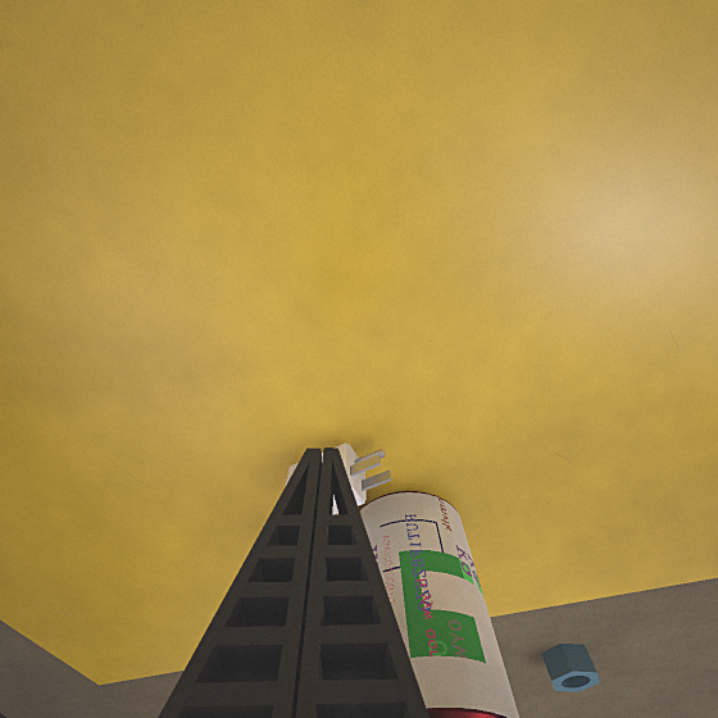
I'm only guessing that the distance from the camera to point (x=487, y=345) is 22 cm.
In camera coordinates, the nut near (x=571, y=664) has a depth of 31.2 cm.
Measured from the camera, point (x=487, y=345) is 18.1 cm away.
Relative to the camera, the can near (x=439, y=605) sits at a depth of 16.7 cm.
